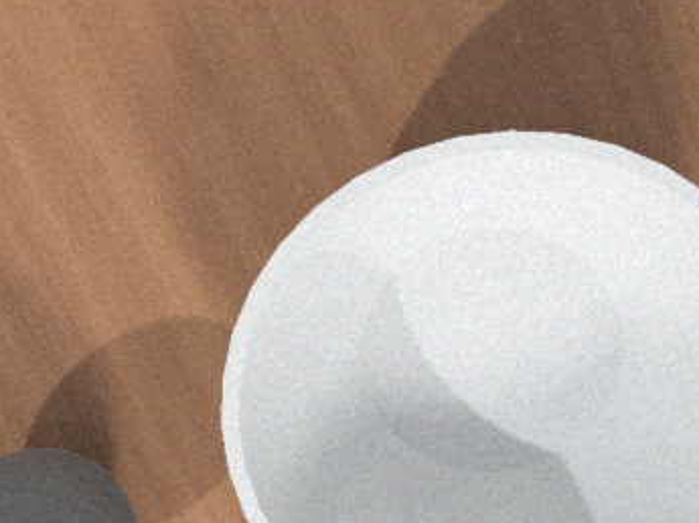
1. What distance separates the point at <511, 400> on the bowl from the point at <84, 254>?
Approximately 94 mm
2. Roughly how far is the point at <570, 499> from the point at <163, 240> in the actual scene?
Approximately 100 mm
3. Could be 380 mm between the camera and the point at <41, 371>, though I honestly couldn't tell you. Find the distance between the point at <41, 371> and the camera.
Approximately 223 mm
